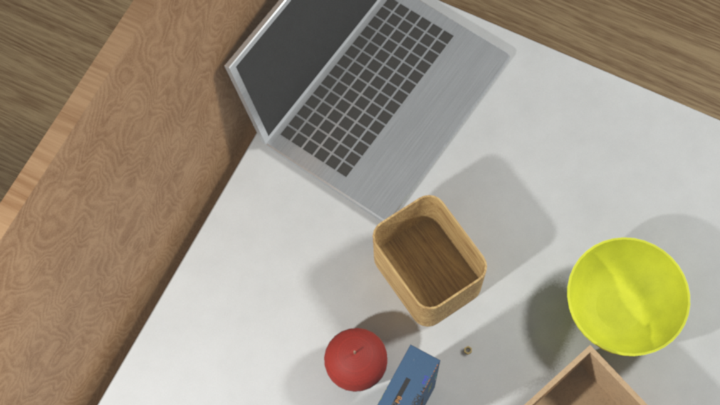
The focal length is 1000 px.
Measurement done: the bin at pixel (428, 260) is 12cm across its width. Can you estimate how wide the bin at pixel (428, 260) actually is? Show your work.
Physical size = 12.0 cm (as stated)
No estimate is needed, so the answer is 12.0 cm.
